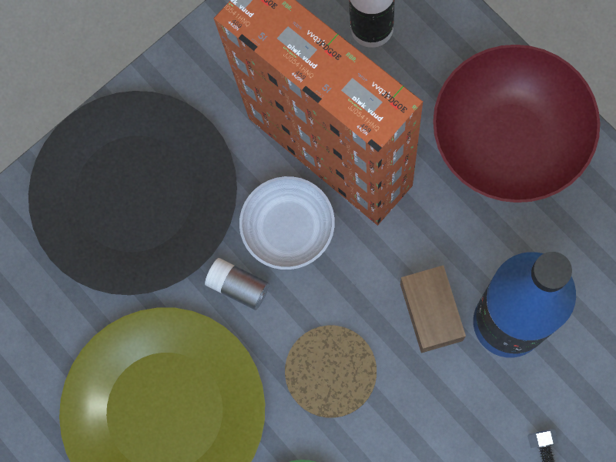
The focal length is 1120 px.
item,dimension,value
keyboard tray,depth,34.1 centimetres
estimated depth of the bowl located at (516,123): 122.6 centimetres
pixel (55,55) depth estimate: 229.7 centimetres
